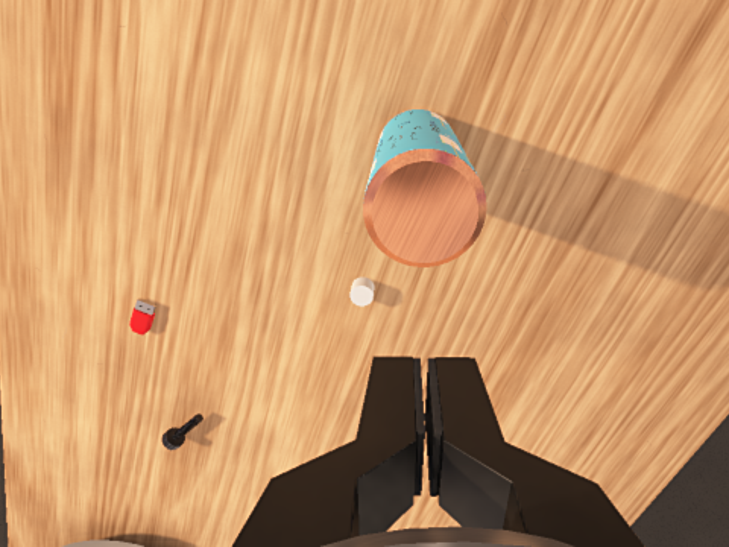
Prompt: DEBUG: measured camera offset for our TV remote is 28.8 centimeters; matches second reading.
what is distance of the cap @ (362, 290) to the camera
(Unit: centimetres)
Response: Around 34.9 centimeters

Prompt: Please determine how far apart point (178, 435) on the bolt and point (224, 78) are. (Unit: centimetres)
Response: Around 30.9 centimeters

